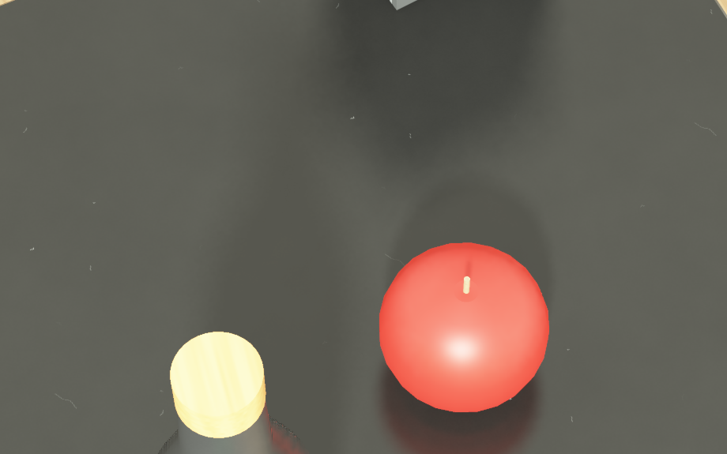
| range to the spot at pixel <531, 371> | 99.3 cm |
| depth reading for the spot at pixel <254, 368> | 77.9 cm |
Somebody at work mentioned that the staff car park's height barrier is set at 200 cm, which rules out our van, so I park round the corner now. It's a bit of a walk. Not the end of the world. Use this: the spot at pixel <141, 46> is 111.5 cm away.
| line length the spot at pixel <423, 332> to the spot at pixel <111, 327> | 14.9 cm |
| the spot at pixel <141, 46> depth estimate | 111.5 cm |
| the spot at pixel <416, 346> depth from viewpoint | 98 cm |
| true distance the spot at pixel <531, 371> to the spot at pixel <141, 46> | 25.3 cm |
